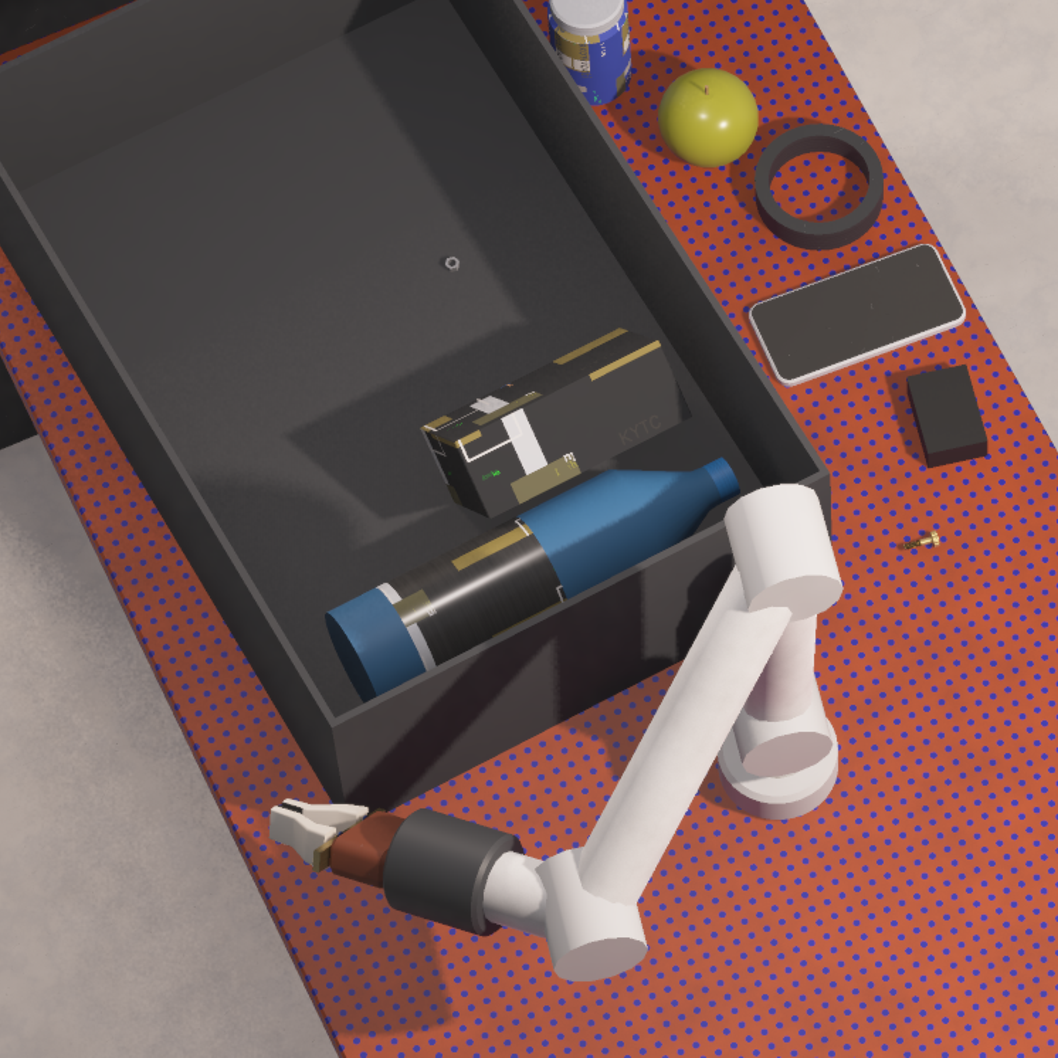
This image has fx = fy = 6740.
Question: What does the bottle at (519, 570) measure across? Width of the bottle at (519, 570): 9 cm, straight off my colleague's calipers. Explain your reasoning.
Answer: Real size ≈ 9.0 cm (as stated)
No estimate is needed, so the answer is 9.0 cm.
